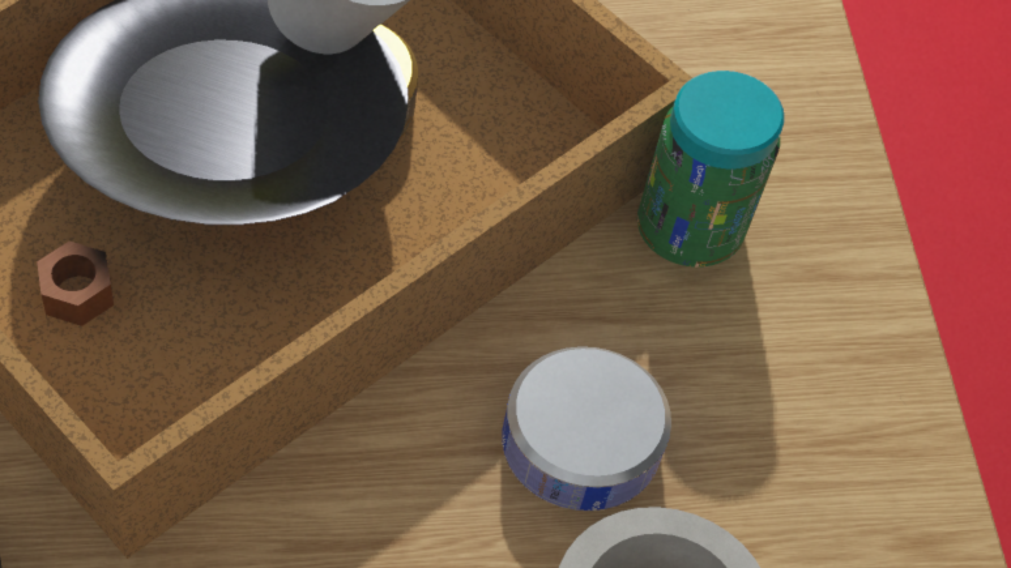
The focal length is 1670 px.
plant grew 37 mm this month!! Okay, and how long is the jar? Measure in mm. About 109 mm.
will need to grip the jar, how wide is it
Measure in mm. About 60 mm.
